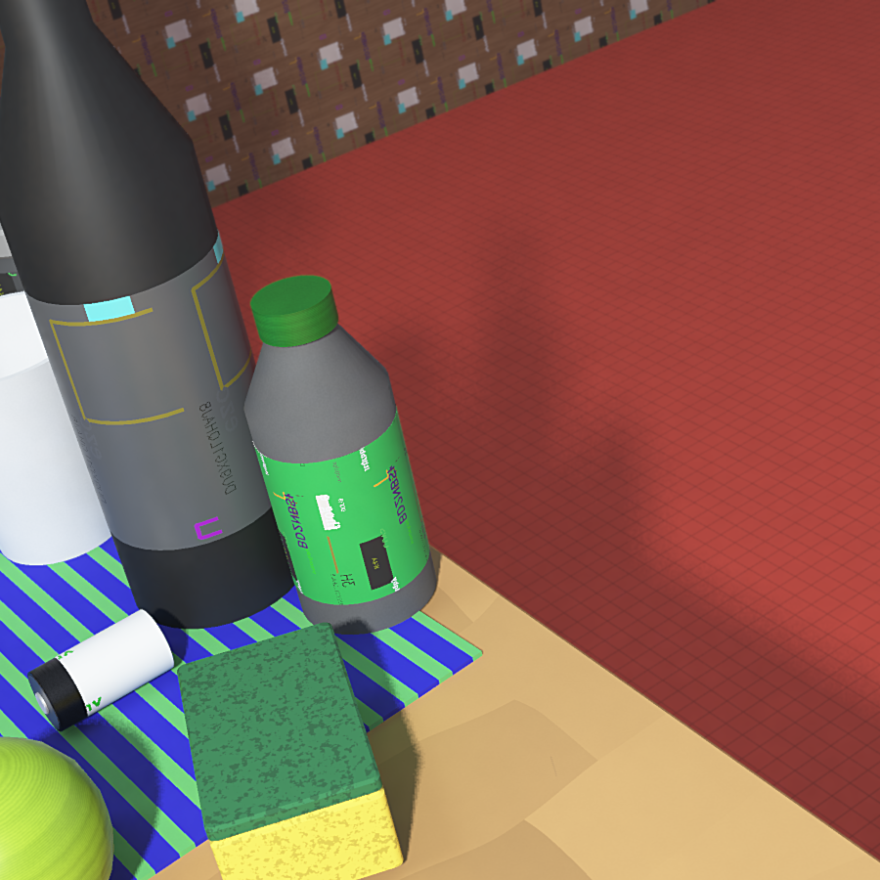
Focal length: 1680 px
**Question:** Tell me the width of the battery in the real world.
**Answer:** 2.5 centimetres.

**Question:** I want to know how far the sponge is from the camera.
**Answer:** 53.7 centimetres.

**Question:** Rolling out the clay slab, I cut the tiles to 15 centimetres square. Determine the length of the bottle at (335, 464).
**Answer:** 14.2 centimetres.

